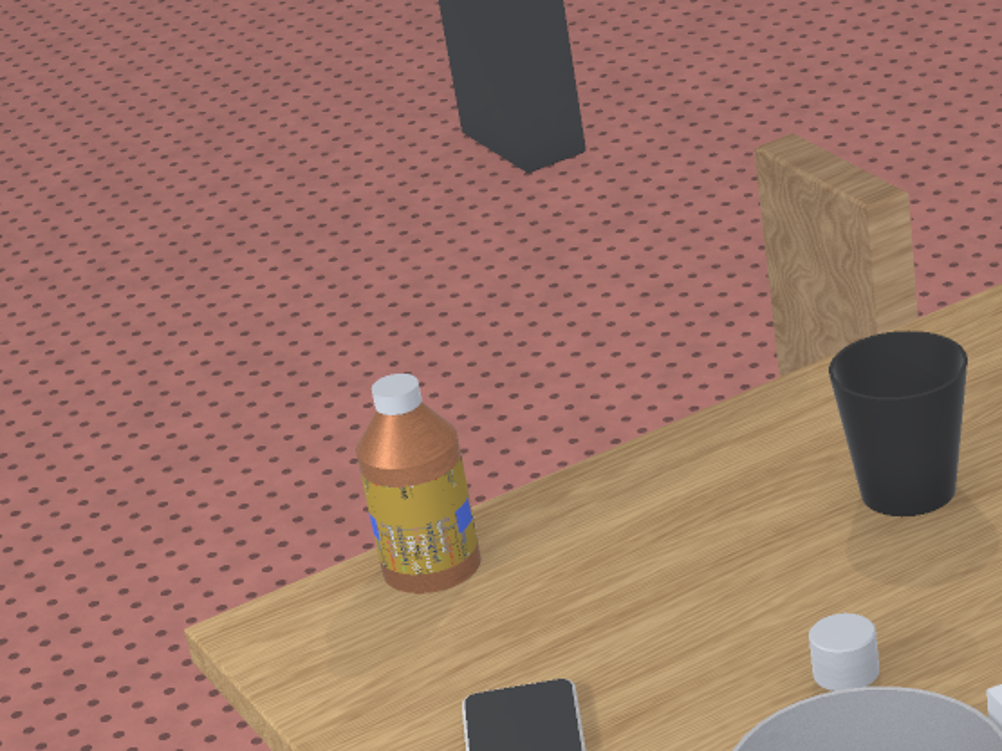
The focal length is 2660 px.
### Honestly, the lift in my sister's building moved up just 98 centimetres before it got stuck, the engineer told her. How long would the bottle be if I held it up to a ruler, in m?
Maybe 0.15 metres.

